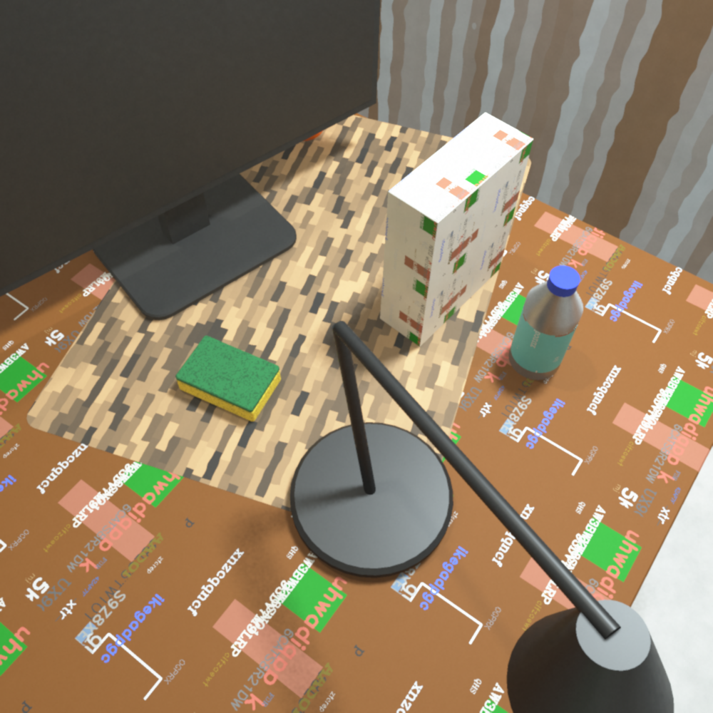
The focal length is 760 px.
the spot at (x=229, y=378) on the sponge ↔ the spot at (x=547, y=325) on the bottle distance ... 13.4 inches.
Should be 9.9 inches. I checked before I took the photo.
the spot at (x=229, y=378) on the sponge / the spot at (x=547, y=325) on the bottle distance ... 9.9 inches.
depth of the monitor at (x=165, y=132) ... 23.5 inches.
